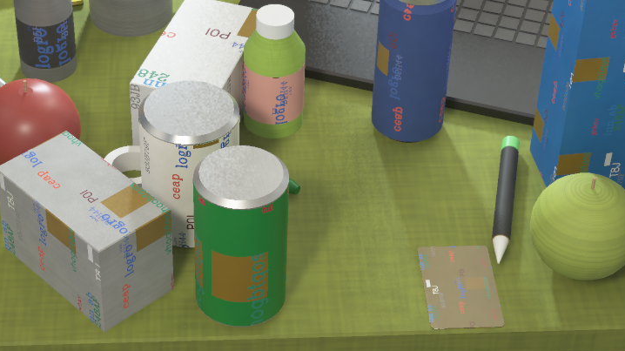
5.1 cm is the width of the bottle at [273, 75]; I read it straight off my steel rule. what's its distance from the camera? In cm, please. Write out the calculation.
Actual size ~ 5.1 cm, as given
Edges: (244, 71), (304, 71)
Apparent size = 304 - 244 = 60 px
Focal length ~ 1570 px
Depth = focal length * actual size / apparent size = 1570 * 5.1 / 60 = 133.4 cm
